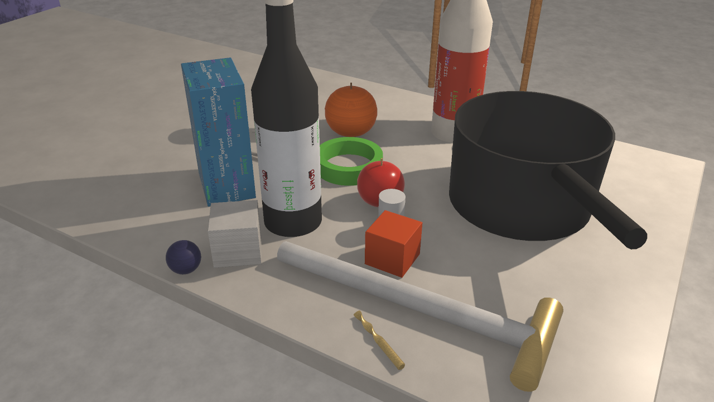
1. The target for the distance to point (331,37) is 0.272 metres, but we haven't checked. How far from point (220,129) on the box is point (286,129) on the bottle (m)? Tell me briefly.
I get 0.126 meters.
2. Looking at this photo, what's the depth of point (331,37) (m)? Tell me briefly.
The camera is 3.107 meters from point (331,37).
